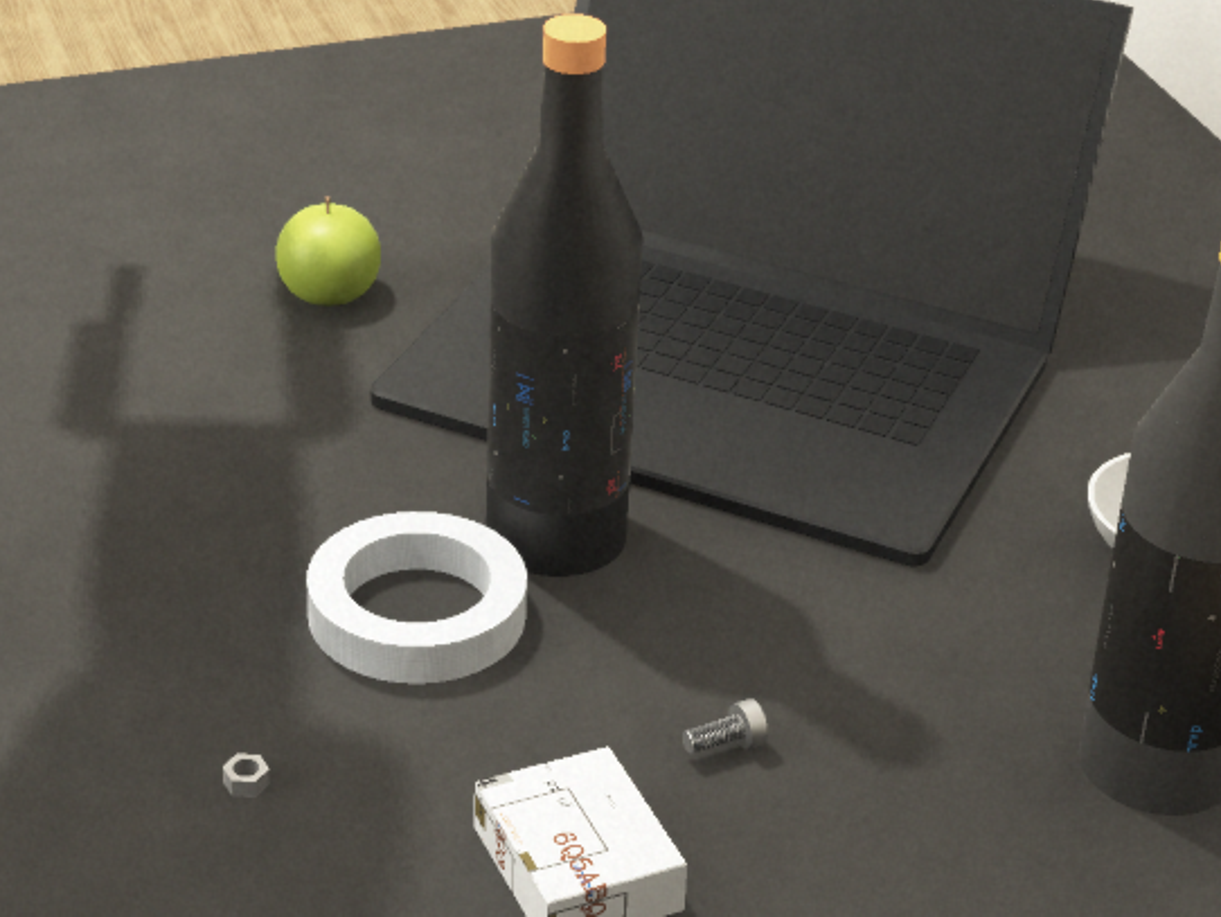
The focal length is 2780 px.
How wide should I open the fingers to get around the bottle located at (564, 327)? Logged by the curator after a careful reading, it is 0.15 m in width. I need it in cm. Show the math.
Actual size ≈ 15.0 cm (as stated)
No estimate is needed, so the answer is 15.0 cm.
